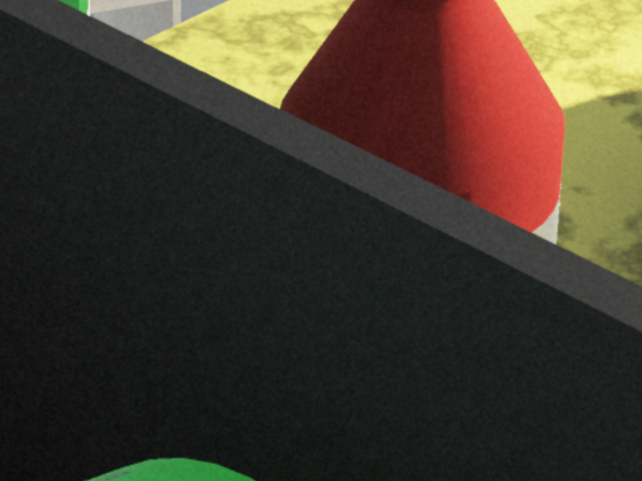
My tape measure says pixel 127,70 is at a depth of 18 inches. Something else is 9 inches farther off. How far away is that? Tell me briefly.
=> That comes to 27 inches.
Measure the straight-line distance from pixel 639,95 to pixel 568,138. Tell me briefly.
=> Measured in 3D, the distance from pixel 639,95 to pixel 568,138 is 1.5 inches.
